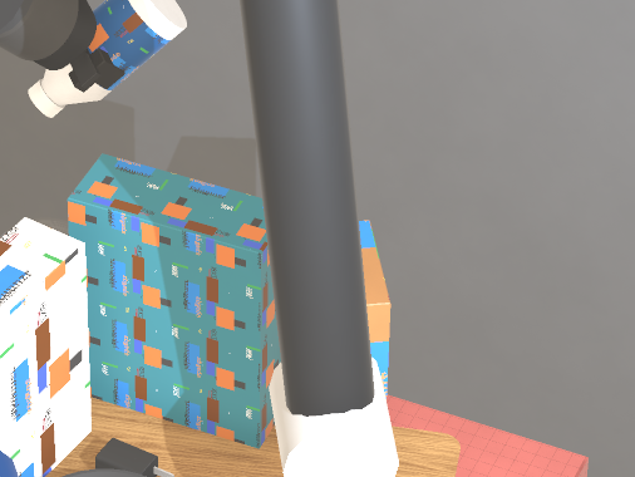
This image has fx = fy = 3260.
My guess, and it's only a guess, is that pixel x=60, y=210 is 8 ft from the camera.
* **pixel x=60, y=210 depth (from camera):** 10 ft
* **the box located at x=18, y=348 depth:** 8 ft
